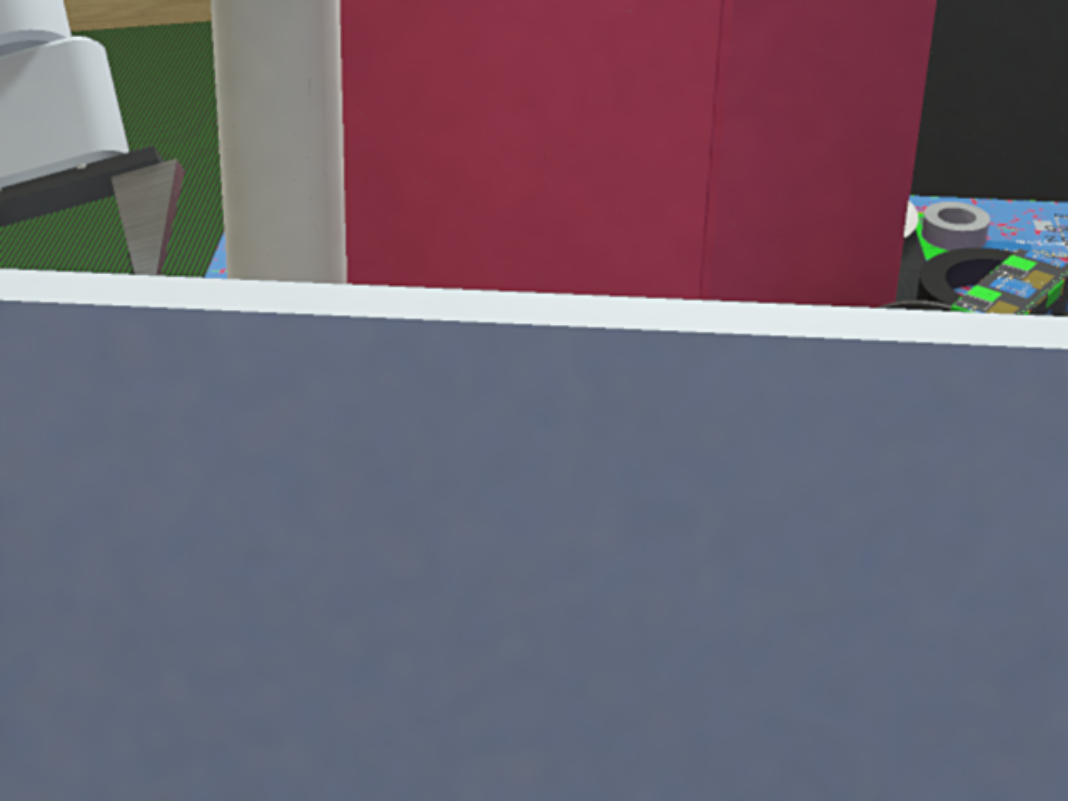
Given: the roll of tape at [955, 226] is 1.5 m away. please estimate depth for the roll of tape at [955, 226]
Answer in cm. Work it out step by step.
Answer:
Distance from the camera ≈ 150.0 cm (given)
So the depth is 150.0 cm.
